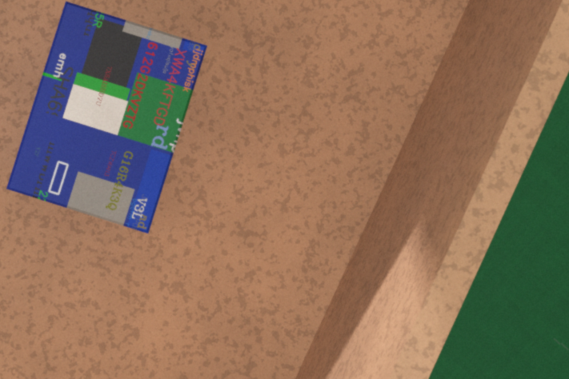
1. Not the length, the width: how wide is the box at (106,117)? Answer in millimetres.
I'd say 49 millimetres.
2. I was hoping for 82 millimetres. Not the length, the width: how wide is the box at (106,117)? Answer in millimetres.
I'd put it at 49 millimetres.
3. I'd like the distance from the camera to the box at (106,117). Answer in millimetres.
It's 643 millimetres away.
